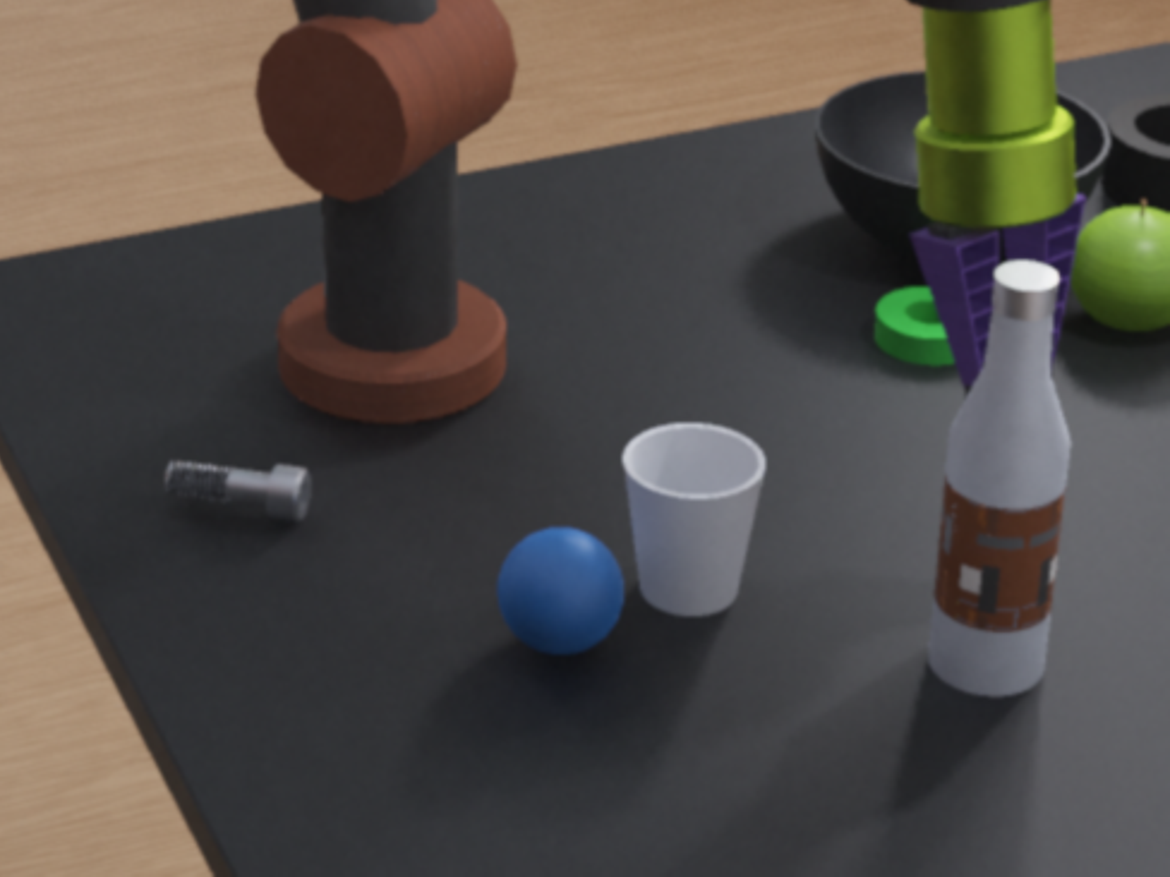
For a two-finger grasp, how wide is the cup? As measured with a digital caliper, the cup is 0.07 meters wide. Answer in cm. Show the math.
Physical size ≈ 7.0 cm (your figure)
There's nothing to calculate: the width is 7.0 cm.
